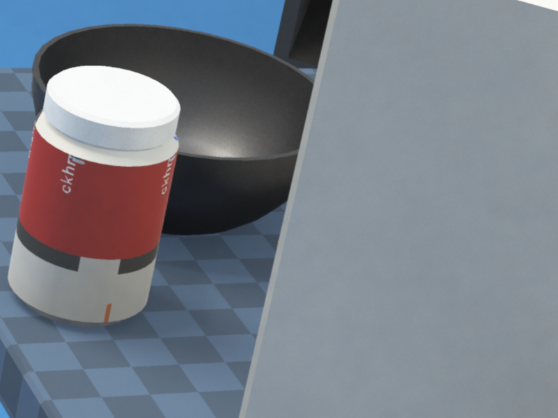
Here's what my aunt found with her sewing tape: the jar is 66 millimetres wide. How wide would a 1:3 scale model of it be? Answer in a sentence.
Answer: Going by the figure you gave, it's 22 millimetres.
